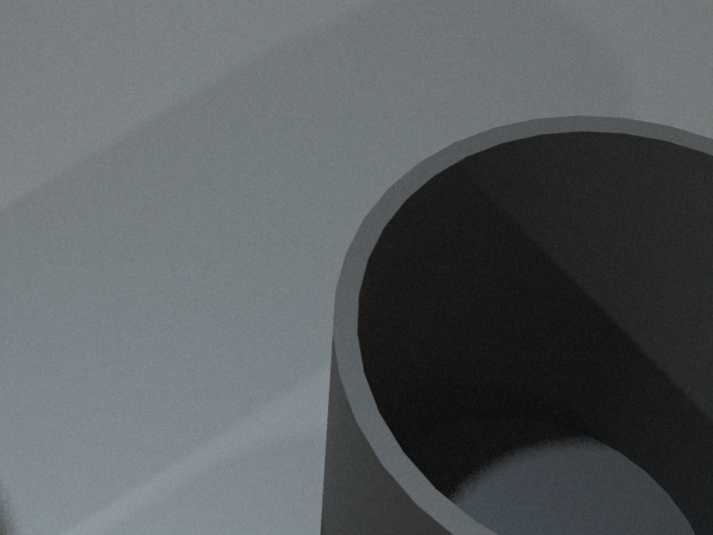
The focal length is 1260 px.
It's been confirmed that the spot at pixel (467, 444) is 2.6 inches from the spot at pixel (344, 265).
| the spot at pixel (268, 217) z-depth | 8.2 inches. |
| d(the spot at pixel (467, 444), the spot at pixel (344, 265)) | 2.6 inches. |
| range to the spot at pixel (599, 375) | 6.8 inches. |
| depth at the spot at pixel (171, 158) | 8.5 inches. |
